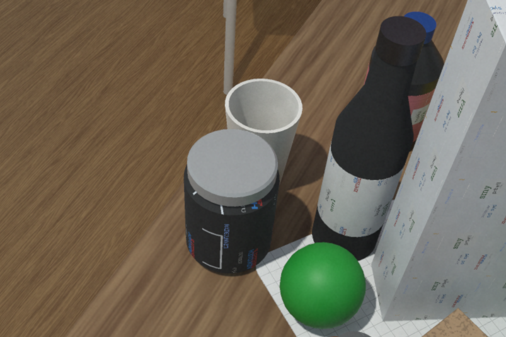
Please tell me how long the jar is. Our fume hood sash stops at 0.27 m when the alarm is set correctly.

about 0.123 m

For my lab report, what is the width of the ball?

about 0.066 m

